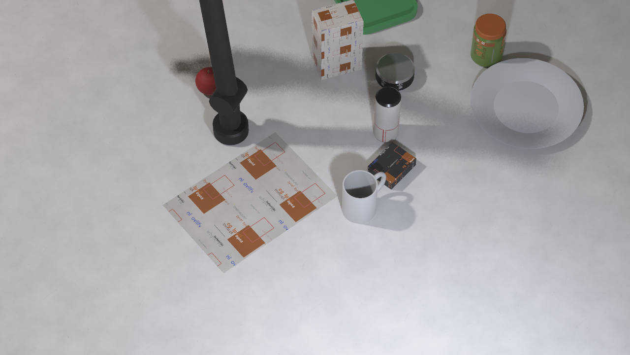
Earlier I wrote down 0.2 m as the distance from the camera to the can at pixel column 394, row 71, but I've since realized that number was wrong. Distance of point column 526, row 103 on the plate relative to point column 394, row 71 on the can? approx 0.3 m
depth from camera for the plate The camera is 3.4 m from the plate.
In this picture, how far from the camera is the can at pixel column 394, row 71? Its depth is about 3.4 m.
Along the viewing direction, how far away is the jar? That's 3.4 m.
